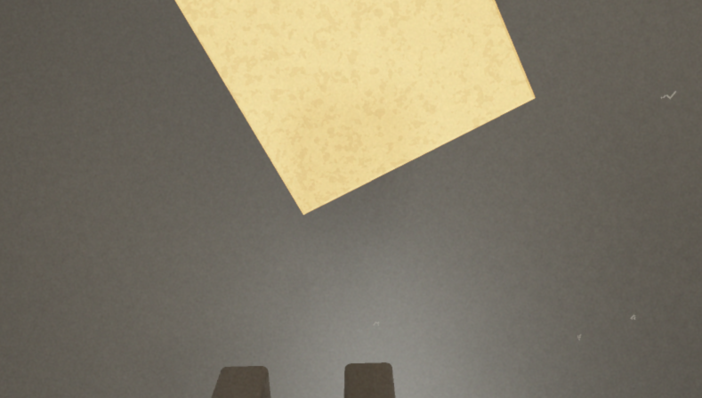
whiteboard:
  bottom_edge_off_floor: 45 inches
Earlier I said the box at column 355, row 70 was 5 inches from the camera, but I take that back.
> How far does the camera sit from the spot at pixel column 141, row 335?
About 9.3 inches.
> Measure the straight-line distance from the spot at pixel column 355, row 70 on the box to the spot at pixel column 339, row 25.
About 0.5 inches.
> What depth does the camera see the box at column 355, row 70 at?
About 6 inches.
